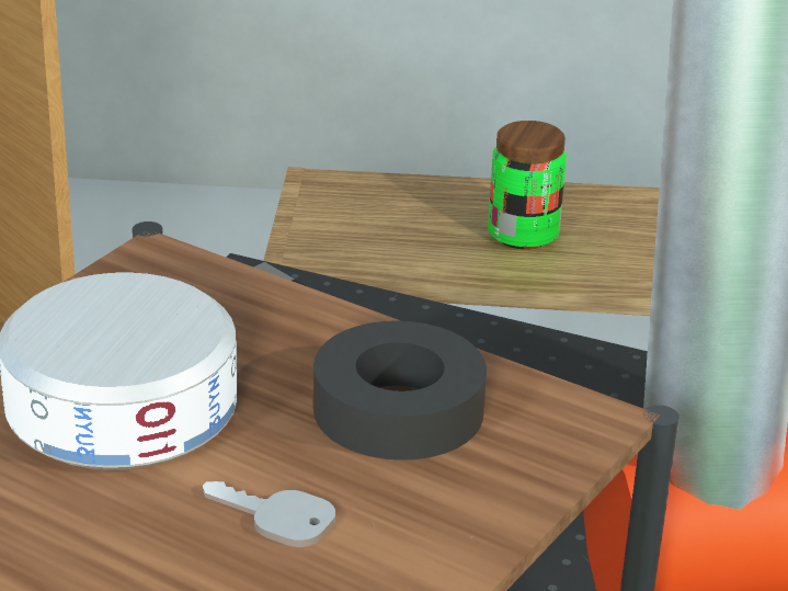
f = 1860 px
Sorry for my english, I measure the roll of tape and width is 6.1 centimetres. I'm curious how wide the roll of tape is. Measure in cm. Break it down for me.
Actual span ≈ 6.1 cm (as stated)
There's nothing to calculate: the width is 6.1 cm.
